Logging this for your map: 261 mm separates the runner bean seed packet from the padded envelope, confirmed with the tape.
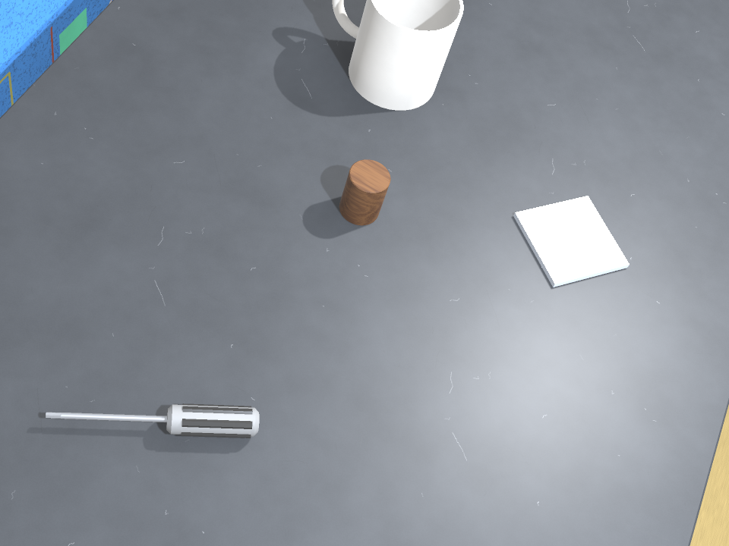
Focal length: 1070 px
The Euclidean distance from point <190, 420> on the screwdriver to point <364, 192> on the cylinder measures 229 mm.
